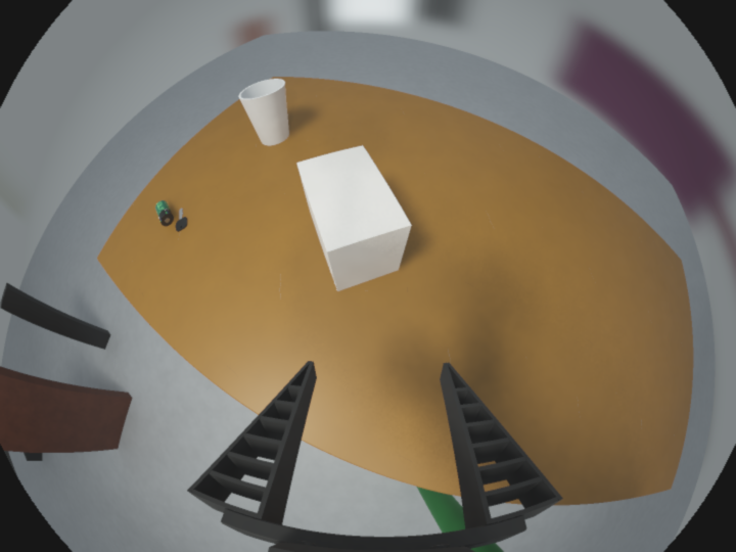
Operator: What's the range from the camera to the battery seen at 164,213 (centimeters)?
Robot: 32
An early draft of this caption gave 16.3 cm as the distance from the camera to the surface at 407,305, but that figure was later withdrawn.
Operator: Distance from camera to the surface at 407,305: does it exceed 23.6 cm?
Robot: Yes
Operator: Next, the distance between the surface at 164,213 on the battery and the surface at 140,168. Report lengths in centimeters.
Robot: 228.7
